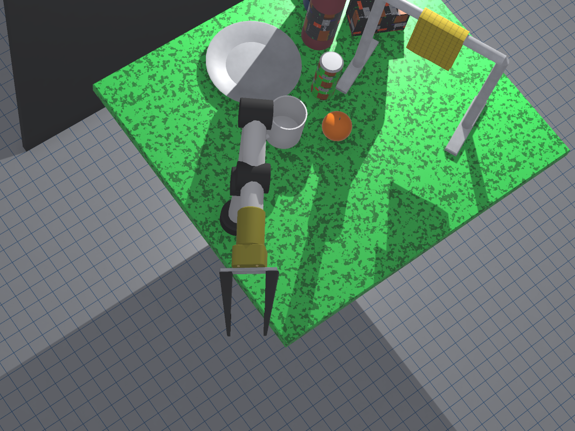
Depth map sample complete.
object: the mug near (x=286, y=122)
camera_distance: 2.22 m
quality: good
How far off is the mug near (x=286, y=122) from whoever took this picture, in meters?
2.22 m

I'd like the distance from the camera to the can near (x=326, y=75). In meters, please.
Roughly 2.17 m

